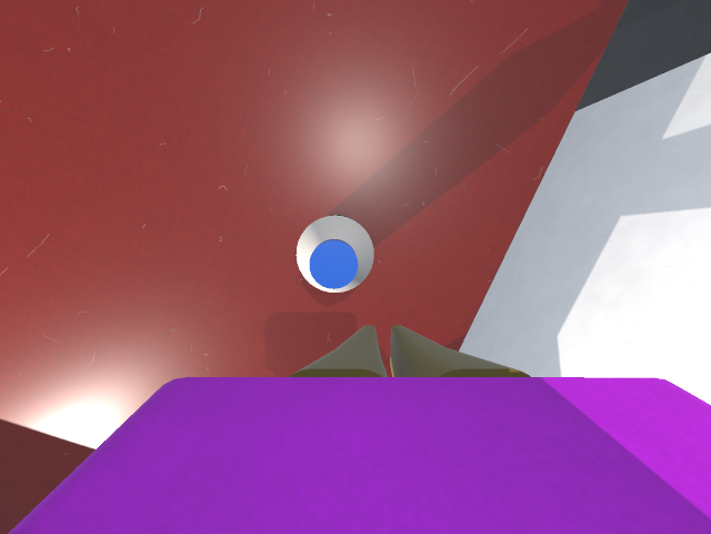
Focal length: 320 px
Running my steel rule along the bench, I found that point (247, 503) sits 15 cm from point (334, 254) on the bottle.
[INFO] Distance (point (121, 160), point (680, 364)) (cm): 65.9
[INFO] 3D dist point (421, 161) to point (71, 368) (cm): 40.1
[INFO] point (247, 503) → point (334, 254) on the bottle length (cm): 15
